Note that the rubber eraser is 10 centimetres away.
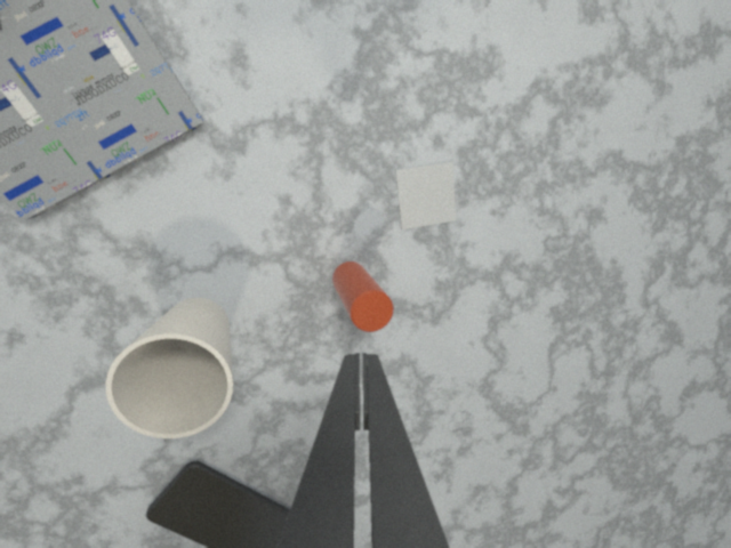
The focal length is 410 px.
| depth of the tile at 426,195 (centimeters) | 35.7 |
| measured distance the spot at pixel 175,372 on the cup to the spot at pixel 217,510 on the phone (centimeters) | 16.8 |
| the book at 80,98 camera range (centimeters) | 27.1 |
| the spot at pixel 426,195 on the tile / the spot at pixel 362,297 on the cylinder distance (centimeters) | 12.9 |
